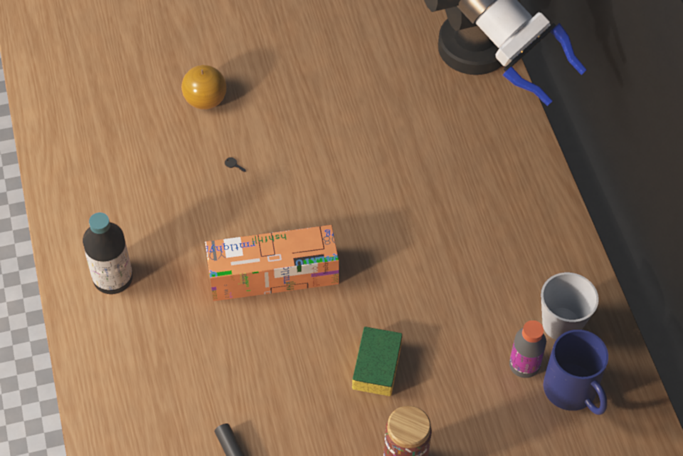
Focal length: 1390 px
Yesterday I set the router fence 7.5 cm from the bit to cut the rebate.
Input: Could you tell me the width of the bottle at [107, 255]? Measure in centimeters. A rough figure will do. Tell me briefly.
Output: roughly 6 cm
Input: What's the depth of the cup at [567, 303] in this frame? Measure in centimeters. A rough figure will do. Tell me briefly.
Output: 217 cm or so.
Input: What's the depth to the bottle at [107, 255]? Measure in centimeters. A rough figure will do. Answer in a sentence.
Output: It's about 210 cm away.
